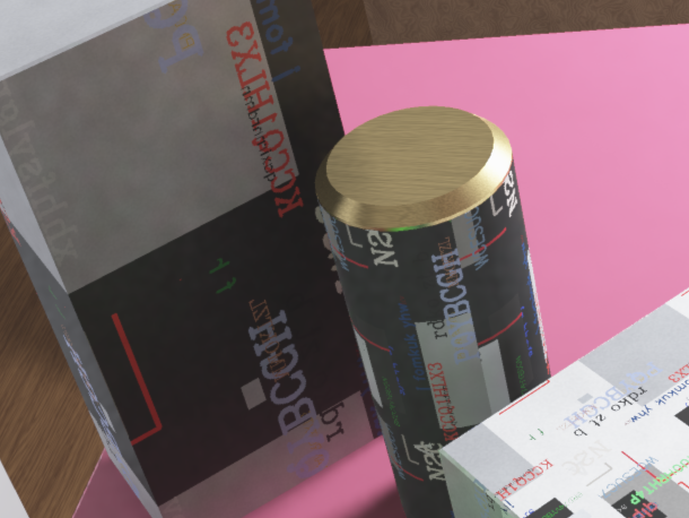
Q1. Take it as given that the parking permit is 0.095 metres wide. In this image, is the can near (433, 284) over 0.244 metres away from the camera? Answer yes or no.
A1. yes

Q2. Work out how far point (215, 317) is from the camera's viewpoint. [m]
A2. approximately 0.442 metres

